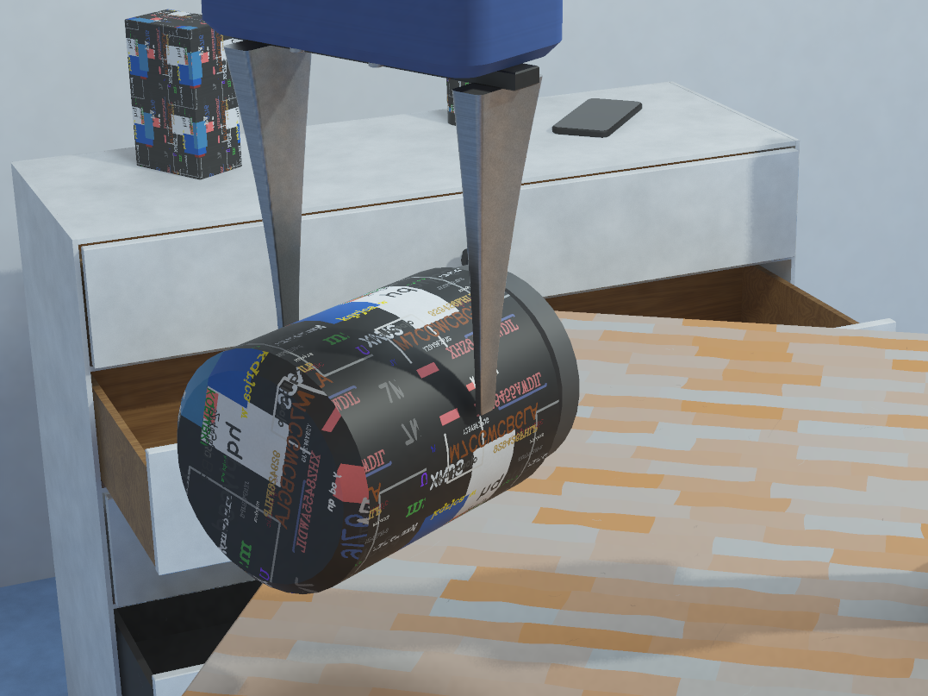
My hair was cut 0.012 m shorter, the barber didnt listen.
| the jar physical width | 0.085 m |
